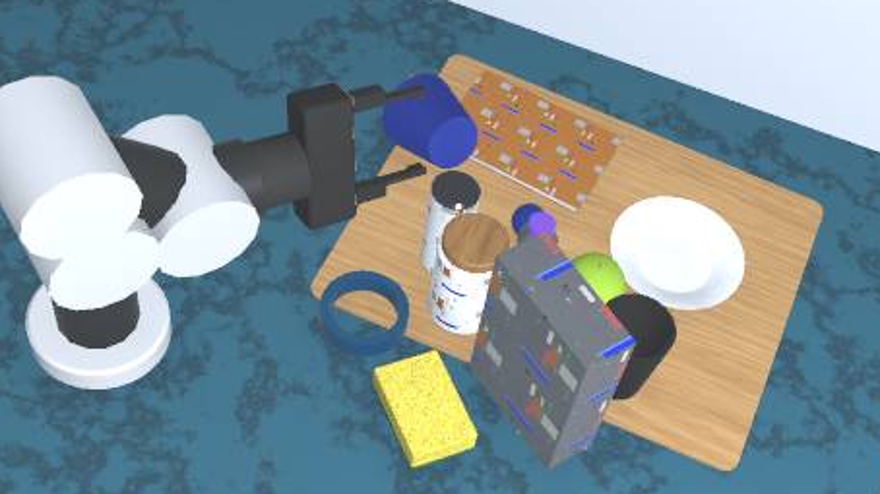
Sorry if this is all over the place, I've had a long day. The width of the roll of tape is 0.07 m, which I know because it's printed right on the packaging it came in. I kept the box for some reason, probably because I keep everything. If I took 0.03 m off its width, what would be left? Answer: 0.04 m
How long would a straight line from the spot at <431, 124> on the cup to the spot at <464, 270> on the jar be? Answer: roughly 0.12 m
